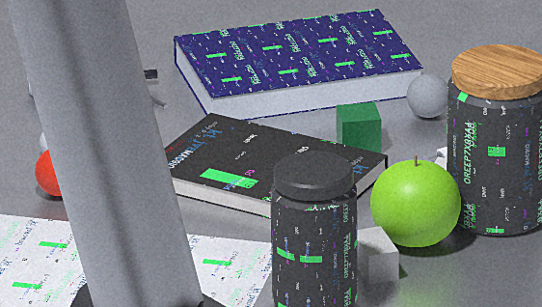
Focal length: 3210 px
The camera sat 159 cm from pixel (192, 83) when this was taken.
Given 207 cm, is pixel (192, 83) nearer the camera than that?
yes
